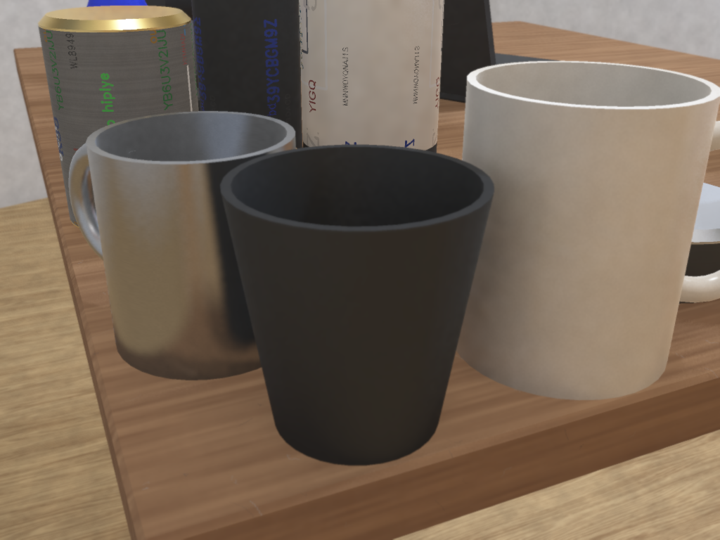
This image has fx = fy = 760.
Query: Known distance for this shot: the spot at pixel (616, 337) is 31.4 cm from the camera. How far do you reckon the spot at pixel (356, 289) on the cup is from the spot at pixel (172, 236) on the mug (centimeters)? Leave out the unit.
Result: 10.2
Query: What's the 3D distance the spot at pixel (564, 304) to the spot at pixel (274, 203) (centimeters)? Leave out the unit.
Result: 12.4
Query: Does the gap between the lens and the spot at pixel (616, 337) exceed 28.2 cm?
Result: Yes.
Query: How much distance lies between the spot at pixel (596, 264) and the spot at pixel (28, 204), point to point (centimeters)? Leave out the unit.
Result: 400.6
